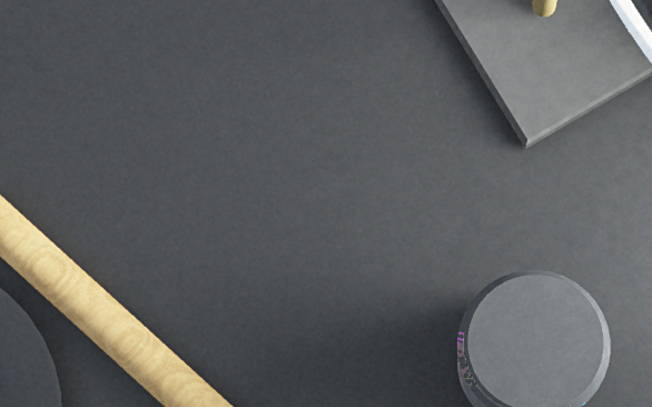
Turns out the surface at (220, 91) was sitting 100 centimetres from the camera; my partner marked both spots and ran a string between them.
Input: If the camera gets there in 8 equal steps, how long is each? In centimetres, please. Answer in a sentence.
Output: That comes to 12.5 centimetres.
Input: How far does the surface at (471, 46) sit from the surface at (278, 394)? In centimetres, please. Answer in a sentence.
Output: It comes to 22.4 centimetres.
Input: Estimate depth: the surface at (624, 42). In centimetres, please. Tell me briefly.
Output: 97.2 centimetres.
